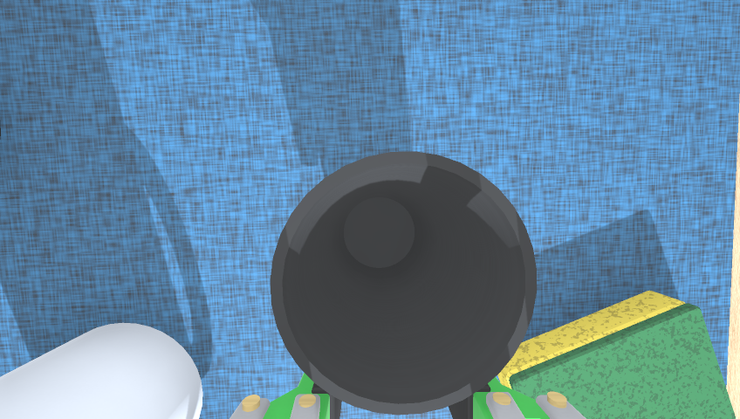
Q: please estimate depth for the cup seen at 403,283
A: 14.6 cm
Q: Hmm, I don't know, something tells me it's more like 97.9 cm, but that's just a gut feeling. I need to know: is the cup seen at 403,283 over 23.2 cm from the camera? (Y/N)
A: N
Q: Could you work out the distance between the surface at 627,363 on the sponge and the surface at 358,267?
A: 15.3 cm
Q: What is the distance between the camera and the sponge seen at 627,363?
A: 15.7 cm
